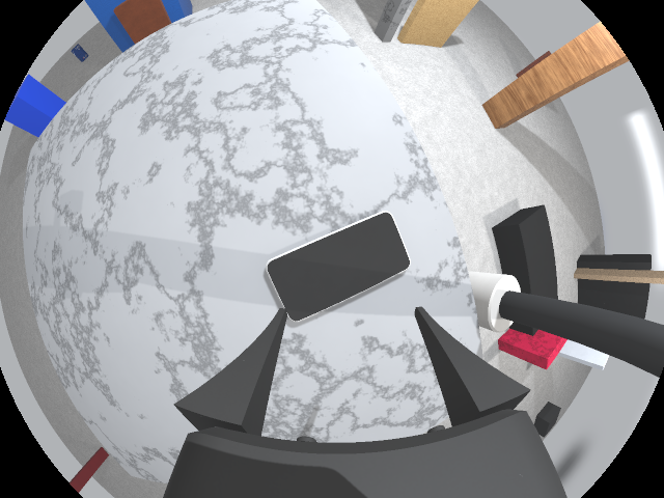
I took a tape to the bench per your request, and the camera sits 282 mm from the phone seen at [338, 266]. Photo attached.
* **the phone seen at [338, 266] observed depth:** 282 mm
